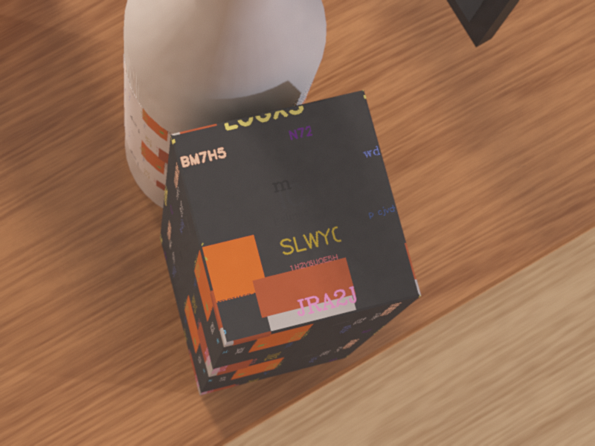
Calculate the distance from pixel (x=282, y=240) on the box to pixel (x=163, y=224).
approx 16.3 centimetres
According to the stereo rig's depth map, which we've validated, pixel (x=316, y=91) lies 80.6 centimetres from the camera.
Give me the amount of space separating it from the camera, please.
It's 80.6 centimetres, as stated.
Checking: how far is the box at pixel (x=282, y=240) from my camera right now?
The depth is 57.8 centimetres.
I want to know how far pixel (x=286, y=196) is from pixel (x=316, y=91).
Straight line: 23.2 centimetres.
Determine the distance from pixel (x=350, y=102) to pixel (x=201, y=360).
Straight line: 16.2 centimetres.
